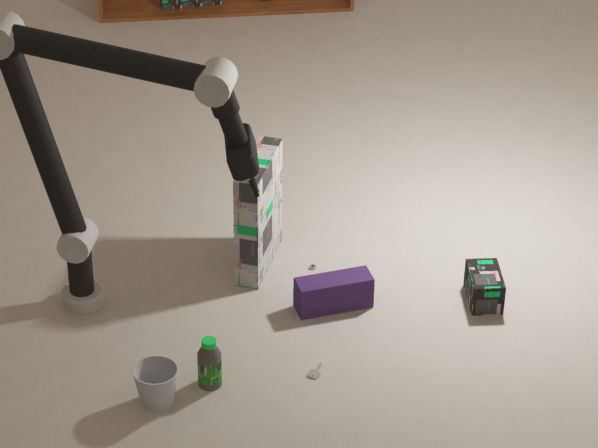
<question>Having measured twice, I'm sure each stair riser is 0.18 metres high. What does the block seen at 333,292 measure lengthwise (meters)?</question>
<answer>~0.18 metres</answer>
